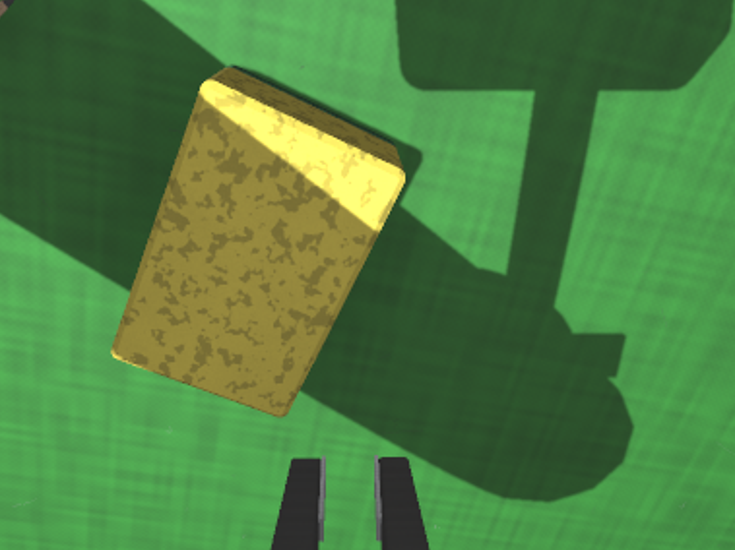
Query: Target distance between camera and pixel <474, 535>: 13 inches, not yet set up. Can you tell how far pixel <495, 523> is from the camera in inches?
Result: 11.1 inches, roughly.
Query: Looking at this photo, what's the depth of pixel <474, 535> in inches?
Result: Around 11.2 inches.
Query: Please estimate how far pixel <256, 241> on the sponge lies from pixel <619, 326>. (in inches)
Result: approx 5.6 inches
